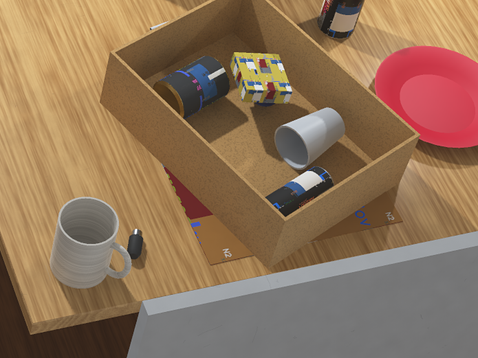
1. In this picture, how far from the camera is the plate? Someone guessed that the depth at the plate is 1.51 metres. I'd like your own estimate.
~2.78 metres
